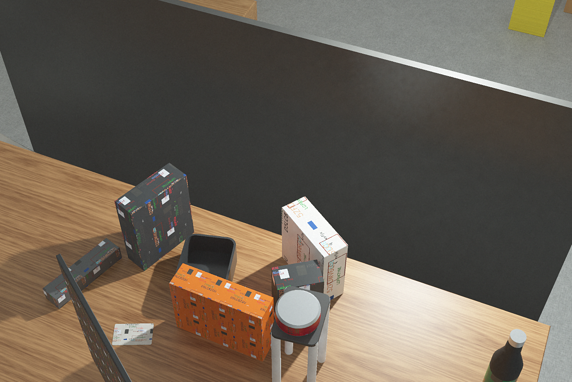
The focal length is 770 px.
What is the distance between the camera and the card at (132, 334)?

roughly 5.6 feet

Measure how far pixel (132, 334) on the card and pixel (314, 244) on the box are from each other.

roughly 1.5 feet

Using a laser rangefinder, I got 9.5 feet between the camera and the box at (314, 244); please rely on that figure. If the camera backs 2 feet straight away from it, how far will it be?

11.5 feet

